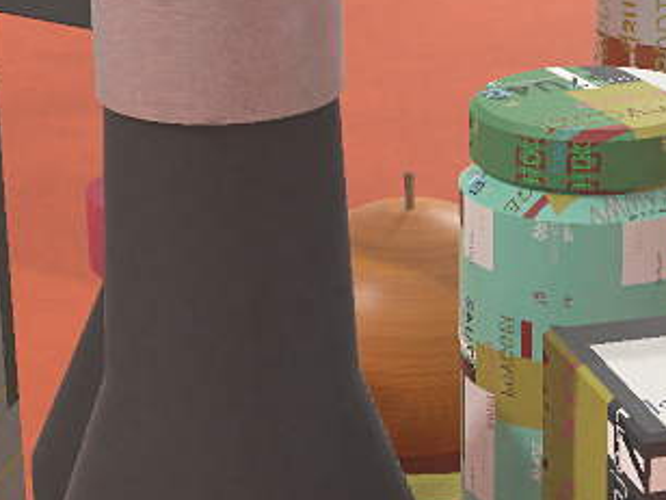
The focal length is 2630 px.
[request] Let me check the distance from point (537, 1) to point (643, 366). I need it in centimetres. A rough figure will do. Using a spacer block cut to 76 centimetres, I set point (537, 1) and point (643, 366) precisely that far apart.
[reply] It comes to 76 centimetres.
